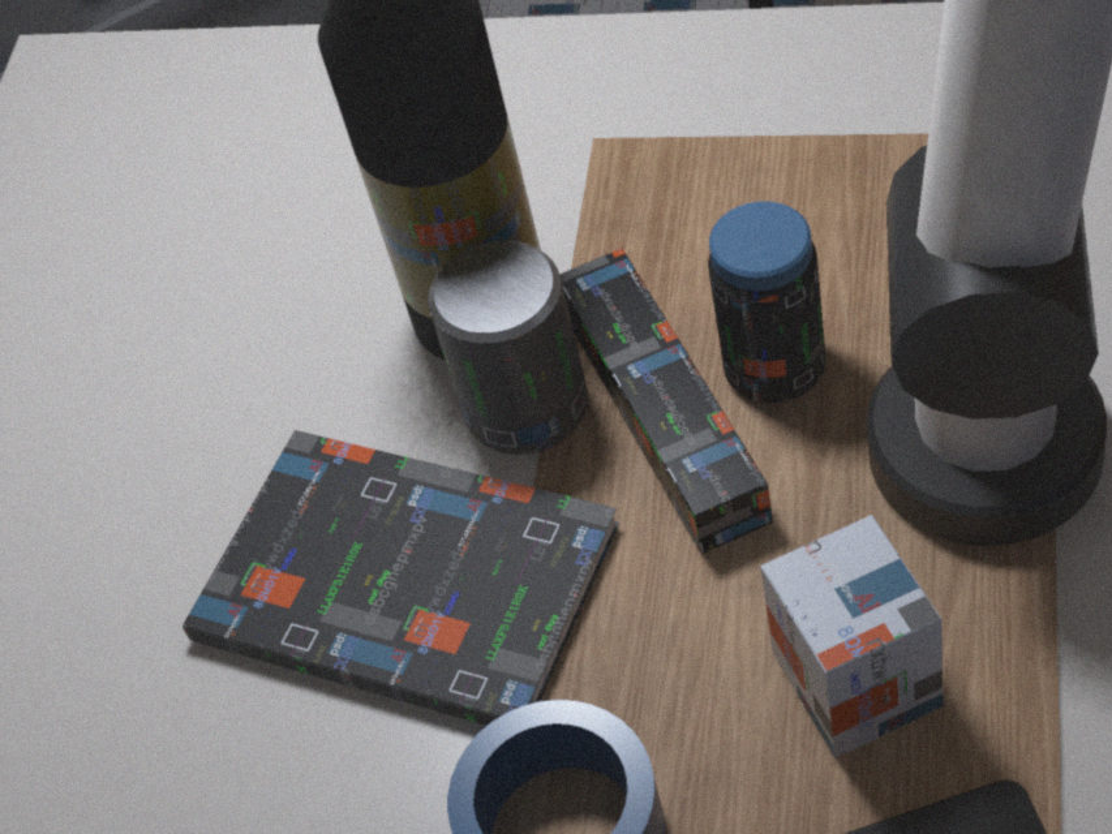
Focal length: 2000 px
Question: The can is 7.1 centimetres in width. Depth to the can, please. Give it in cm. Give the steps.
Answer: Real span ~ 7.1 cm (your figure)
Edges: (449, 367), (572, 328)
Span in pixels = sqrt((572 - 449)**2 + (367 - 328)**2) = 129 px
Distance = focal length * real span / span in pixels = 2000 * 7.1 / 129 = 110.1 cm
